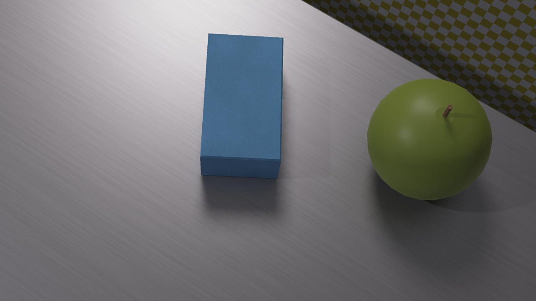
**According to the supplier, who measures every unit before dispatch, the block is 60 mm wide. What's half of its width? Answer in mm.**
30 mm

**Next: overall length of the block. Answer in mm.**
113 mm

